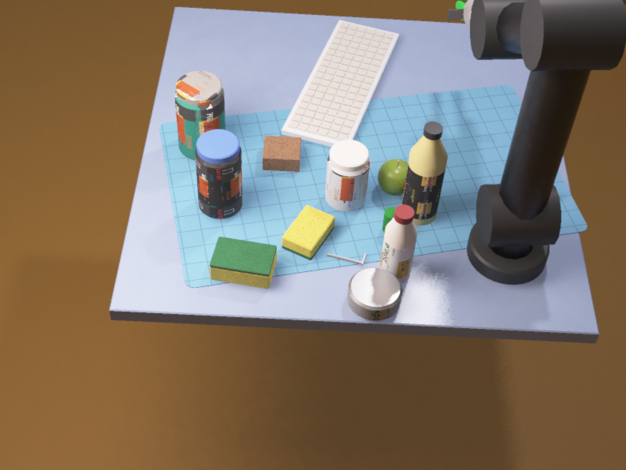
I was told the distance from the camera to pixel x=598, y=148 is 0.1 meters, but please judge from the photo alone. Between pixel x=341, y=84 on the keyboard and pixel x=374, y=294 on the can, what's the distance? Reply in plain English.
Taking depth into account, pixel x=341, y=84 on the keyboard and pixel x=374, y=294 on the can are 0.52 meters apart.
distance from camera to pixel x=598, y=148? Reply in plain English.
Seen from the camera, pixel x=598, y=148 lies at a depth of 2.91 meters.
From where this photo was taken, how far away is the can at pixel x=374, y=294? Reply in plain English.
In camera coordinates, the can at pixel x=374, y=294 has a depth of 1.52 meters.
